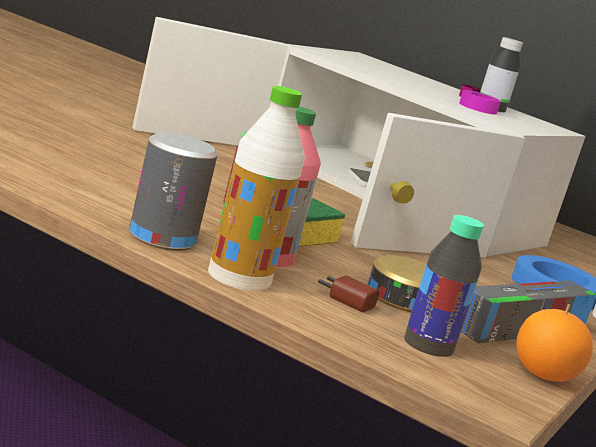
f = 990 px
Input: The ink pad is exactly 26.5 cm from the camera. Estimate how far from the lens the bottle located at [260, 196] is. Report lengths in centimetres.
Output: 97.2 cm
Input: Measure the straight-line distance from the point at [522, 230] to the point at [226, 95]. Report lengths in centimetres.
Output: 49.1 cm
